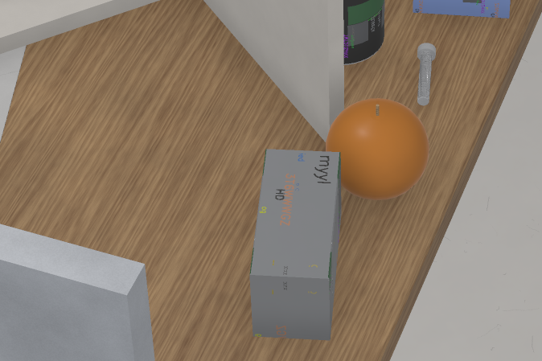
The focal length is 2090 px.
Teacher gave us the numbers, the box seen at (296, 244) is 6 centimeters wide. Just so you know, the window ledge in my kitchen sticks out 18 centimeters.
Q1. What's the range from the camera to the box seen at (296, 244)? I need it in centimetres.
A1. 149

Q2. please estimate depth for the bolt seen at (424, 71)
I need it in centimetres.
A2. 169

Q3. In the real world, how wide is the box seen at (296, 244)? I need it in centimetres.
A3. 6

